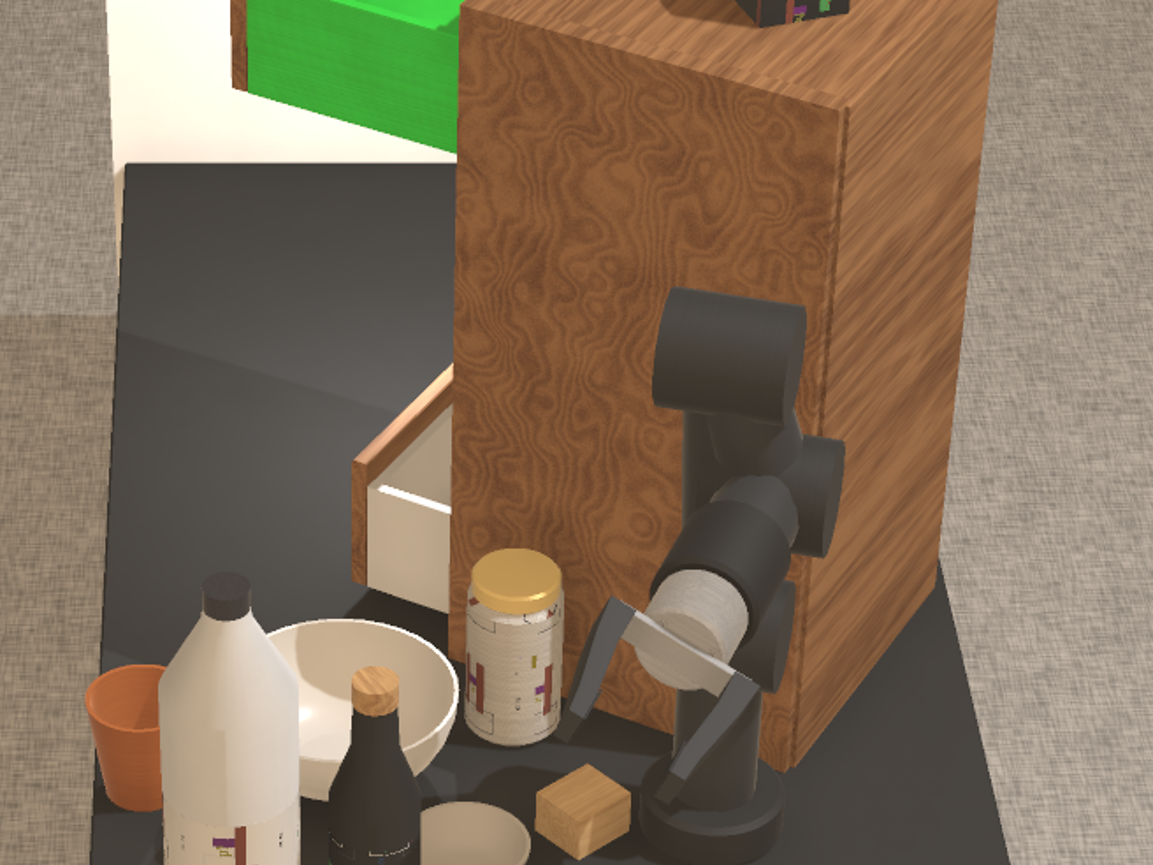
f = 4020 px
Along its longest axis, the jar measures 14 cm.
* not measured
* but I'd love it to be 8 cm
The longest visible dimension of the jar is 14 cm.
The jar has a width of 7 cm.
